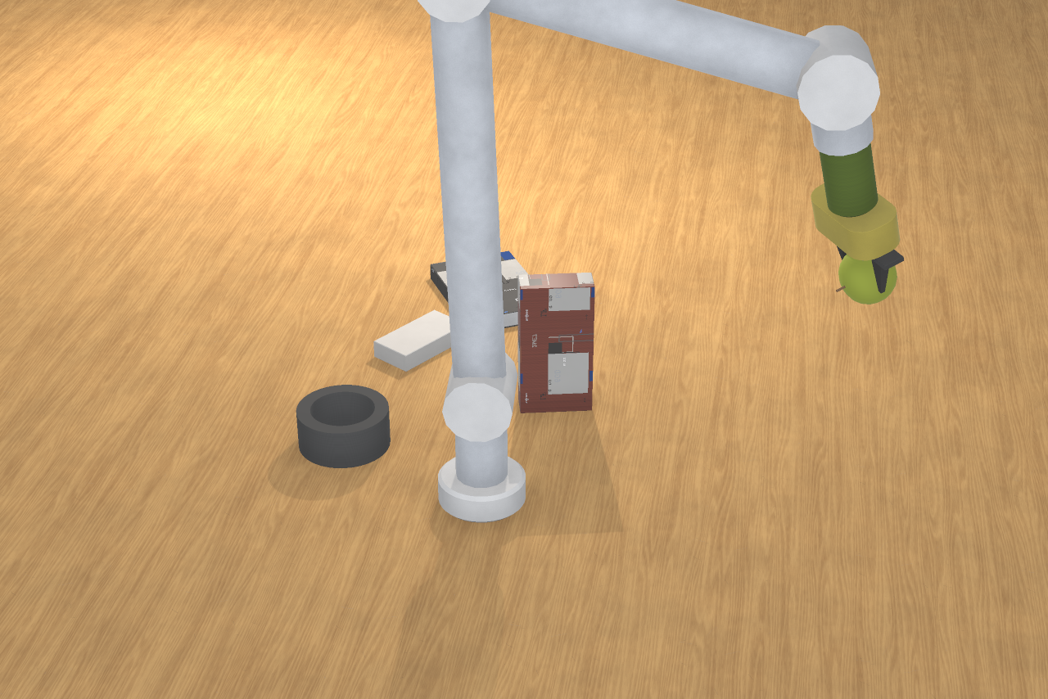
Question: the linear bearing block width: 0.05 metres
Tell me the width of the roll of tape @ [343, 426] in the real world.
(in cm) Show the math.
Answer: Depth ≈ 198.9 cm
Endpoints: (297, 428), (389, 424)
Size in pixels = √((389 - 297)² + (428 - 424)²) = 92 px
Focal length ≈ 1710 px
Physical size = depth × size in pixels / focal length = 198.9 × 92 / 1710 = 10.7 cm
